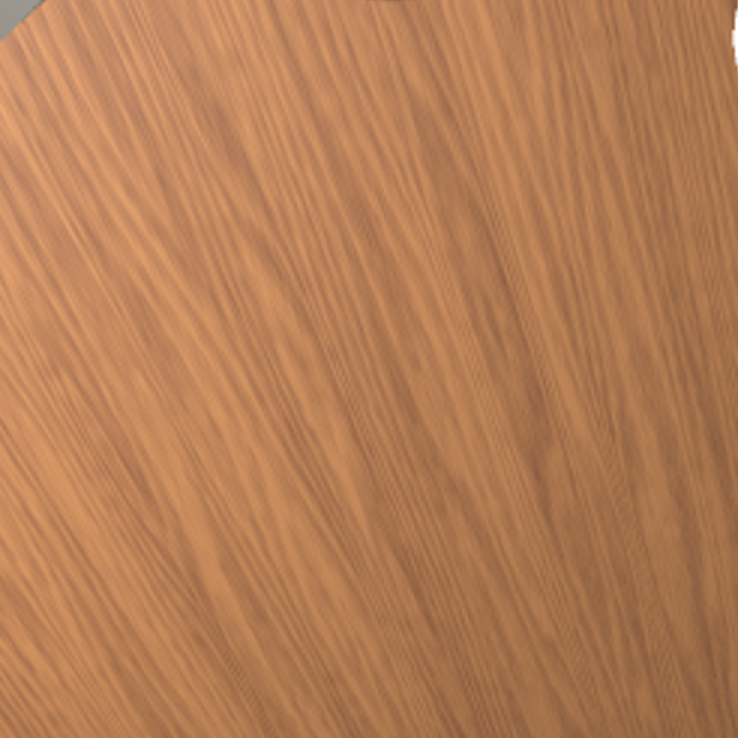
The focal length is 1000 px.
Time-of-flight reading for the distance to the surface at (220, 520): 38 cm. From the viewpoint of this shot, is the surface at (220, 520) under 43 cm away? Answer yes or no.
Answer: yes
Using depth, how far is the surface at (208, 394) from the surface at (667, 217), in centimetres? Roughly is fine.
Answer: 17 cm
